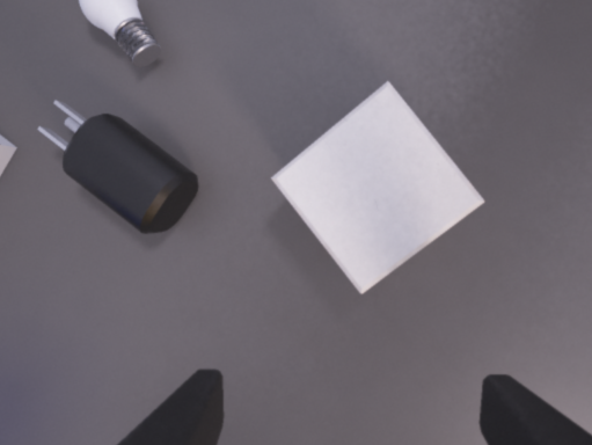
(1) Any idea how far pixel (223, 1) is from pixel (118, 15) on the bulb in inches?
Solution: 1.7
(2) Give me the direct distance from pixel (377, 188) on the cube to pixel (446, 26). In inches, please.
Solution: 3.4
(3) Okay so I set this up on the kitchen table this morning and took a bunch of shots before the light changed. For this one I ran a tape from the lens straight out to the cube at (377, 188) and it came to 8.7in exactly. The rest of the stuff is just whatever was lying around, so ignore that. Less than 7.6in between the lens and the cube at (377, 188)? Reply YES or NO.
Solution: NO
